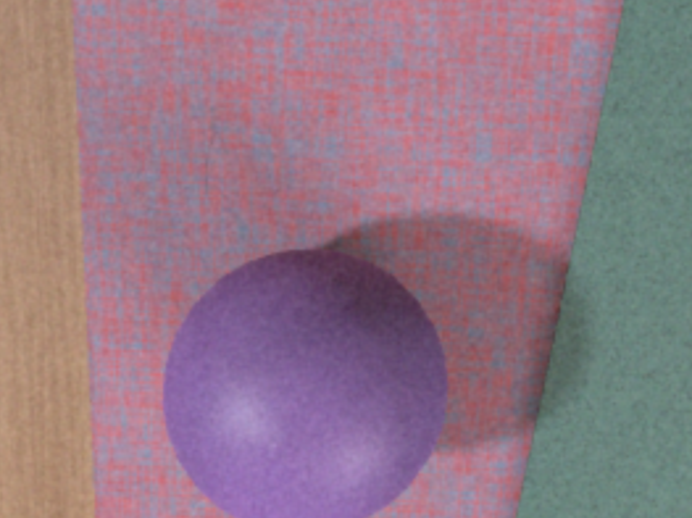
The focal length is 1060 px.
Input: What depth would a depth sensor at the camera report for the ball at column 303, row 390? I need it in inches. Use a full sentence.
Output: The camera is separated from the ball at column 303, row 390 by 8.8 inches.
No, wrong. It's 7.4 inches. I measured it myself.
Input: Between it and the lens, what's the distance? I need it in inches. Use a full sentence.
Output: The distance from the camera to the ball at column 303, row 390 is 7.4 inches.
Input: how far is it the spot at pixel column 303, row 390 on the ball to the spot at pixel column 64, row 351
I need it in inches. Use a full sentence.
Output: The 3D distance between the spot at pixel column 303, row 390 on the ball and the spot at pixel column 64, row 351 comes to 32.6 inches.
